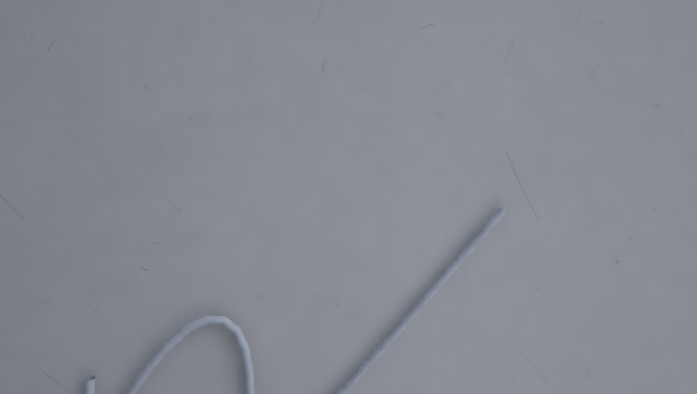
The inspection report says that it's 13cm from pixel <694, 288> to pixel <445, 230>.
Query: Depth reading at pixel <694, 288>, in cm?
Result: 23.8
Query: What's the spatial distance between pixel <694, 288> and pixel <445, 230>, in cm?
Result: 13
